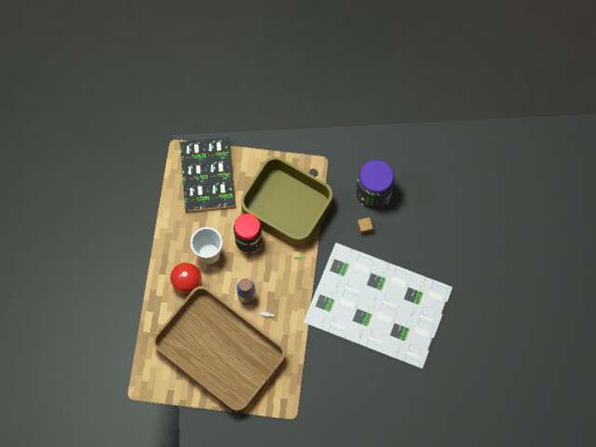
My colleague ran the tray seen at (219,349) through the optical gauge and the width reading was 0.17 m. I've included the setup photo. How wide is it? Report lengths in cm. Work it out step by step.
True size ≈ 17.0 cm, as given
So the width is 17.0 cm.
